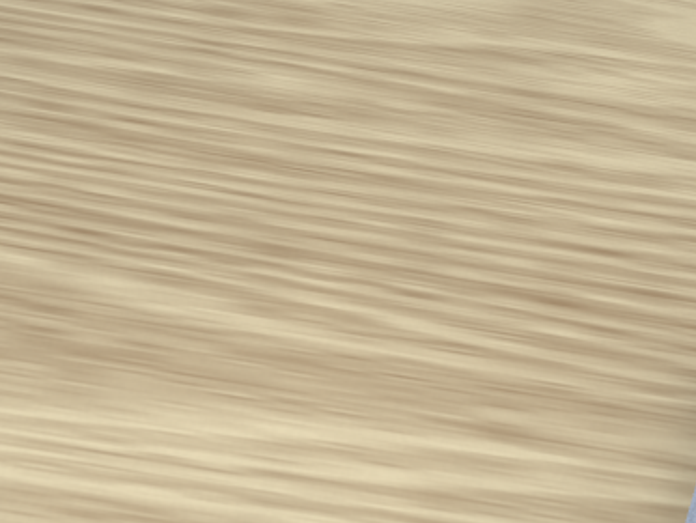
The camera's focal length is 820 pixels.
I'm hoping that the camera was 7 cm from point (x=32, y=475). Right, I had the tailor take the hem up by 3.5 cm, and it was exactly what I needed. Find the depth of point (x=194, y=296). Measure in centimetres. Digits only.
11
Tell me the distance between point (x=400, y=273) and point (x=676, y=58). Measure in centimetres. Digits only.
7
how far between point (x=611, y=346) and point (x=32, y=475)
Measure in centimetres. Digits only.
8
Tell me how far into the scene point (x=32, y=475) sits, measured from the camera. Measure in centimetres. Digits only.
10
